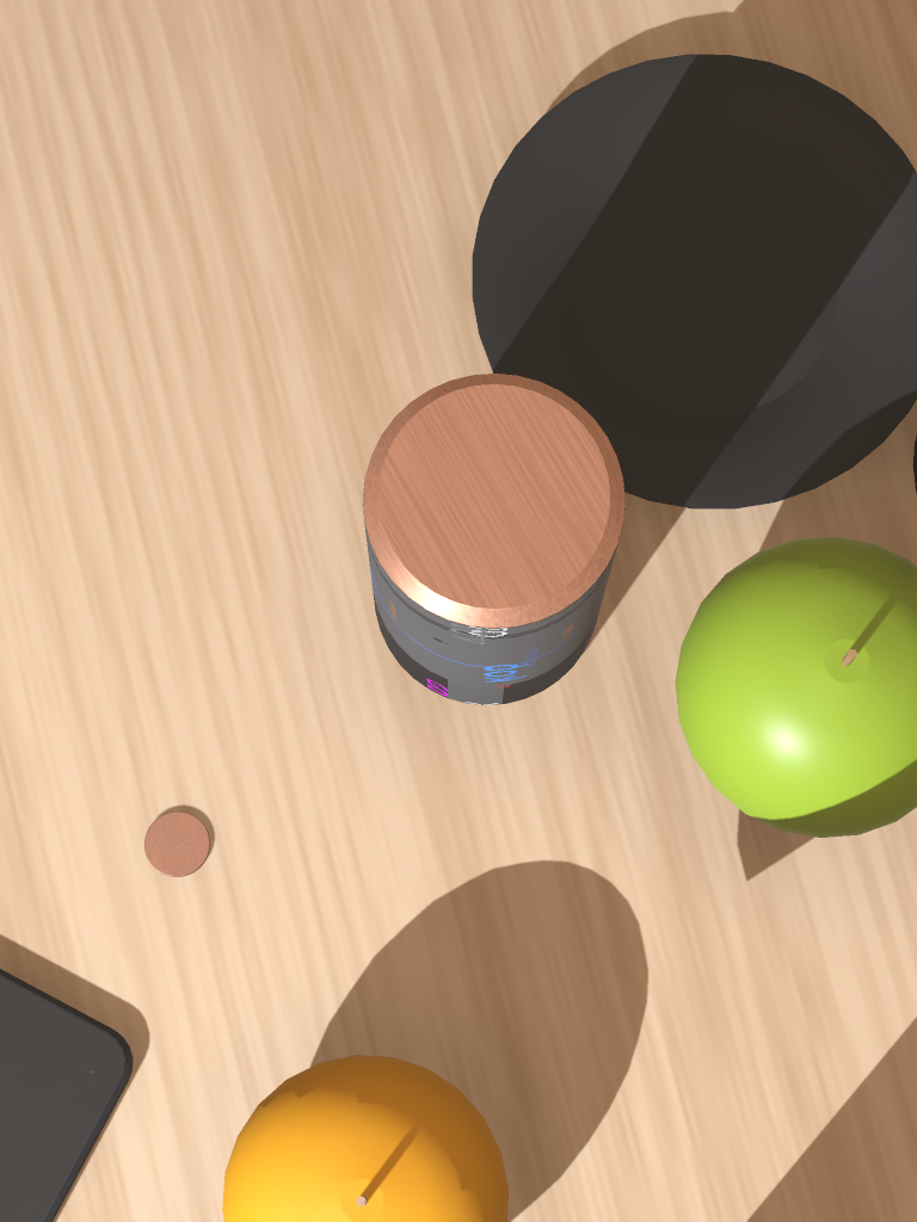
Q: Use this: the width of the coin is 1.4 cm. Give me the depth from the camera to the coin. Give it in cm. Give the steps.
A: Real span ≈ 1.4 cm (from the question)
Edge pixels: (145, 844), (209, 844)
Span in the image = 209 − 145 = 64 px
Focal length ≈ 2700 px
Distance = focal length × real span / span in the image = 2700 × 1.4 / 64 = 59.1 cm
